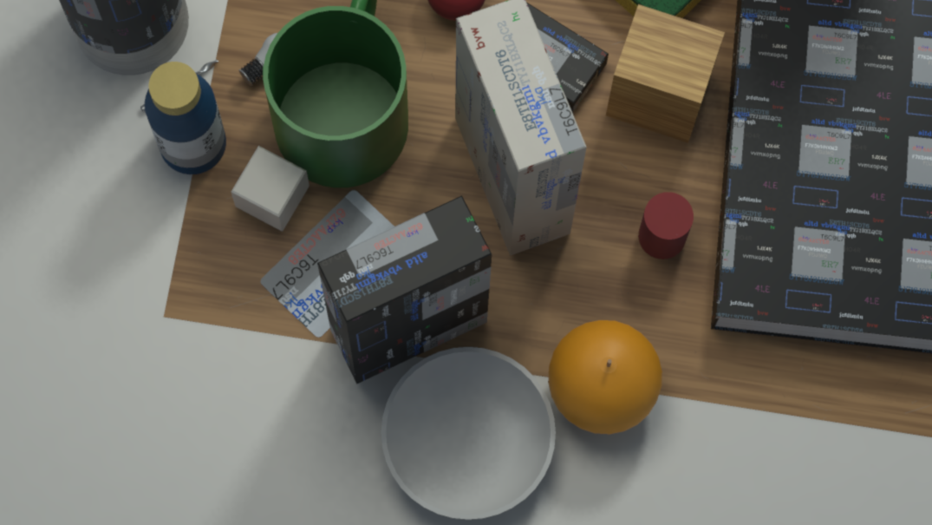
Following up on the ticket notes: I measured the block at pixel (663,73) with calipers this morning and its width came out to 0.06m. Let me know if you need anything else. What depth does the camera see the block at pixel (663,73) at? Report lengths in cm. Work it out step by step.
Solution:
True size ≈ 6.0 cm (as stated)
Endpoints: (620, 58), (705, 87)
Size in the image = √((705 − 620)² + (87 − 58)²) = 90 px
Focal length ≈ 2300 px
Depth = focal length × true size / size in the image = 2300 × 6.0 / 90 = 153.3 cm
